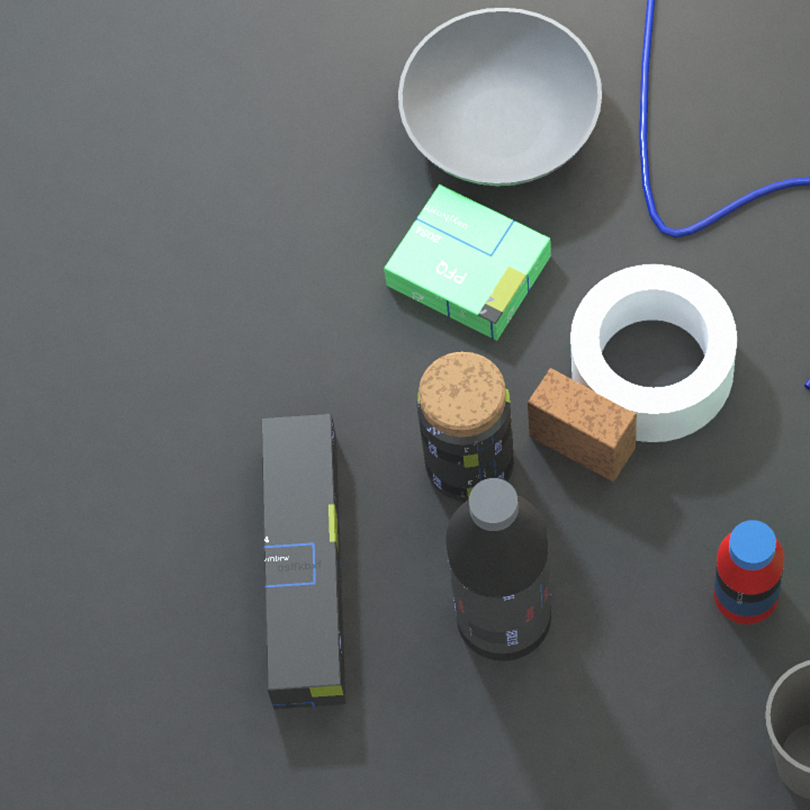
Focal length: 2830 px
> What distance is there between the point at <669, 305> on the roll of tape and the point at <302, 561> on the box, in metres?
0.32 meters
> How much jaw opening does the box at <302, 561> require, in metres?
0.05 meters
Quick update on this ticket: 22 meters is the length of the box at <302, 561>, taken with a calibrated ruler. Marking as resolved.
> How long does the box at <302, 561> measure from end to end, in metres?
It looks closer to 0.2 meters, so I'd double-check that 22 meters.
